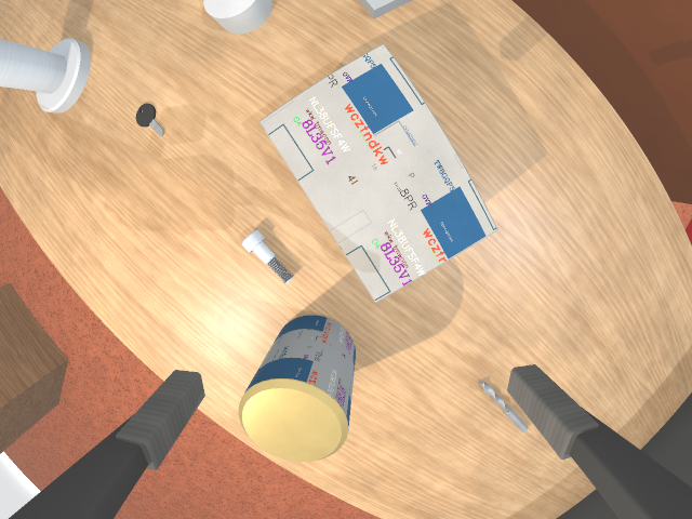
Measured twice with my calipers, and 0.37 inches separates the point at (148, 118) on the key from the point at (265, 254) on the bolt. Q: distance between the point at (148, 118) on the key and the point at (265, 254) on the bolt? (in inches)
Roughly 7 inches. The 0.37 inches figure must have the wrong number or unit.
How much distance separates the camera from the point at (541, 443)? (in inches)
12.4 inches.
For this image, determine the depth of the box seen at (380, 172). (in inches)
7.4 inches.
